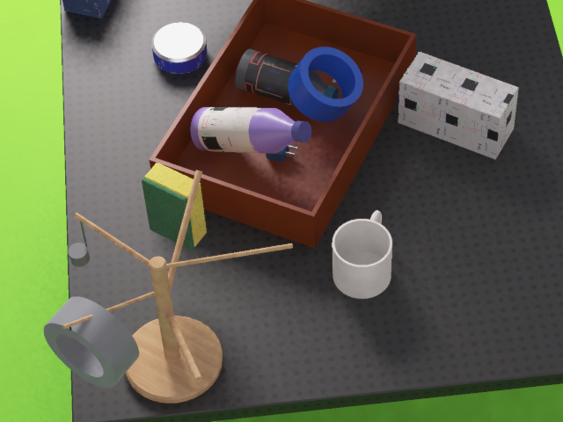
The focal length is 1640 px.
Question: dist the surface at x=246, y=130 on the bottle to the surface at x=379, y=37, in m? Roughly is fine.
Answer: Approximately 0.3 meters.

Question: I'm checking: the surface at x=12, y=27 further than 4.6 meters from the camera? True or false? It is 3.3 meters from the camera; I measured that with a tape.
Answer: False

